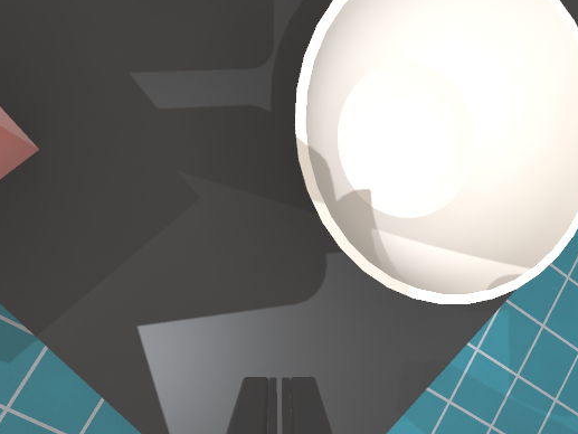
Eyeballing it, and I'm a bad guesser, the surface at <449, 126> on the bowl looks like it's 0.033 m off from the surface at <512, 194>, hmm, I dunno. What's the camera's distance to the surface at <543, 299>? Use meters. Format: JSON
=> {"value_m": 0.204}
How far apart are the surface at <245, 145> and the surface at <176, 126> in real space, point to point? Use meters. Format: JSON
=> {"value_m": 0.023}
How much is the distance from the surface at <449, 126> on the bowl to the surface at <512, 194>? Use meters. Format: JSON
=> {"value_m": 0.032}
